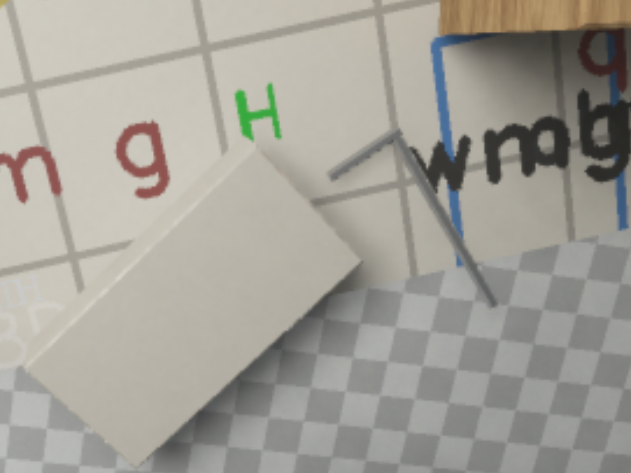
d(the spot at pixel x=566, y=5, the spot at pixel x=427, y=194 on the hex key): 0.083 m
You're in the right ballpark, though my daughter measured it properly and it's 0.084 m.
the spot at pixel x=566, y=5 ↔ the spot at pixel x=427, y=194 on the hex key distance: 0.084 m
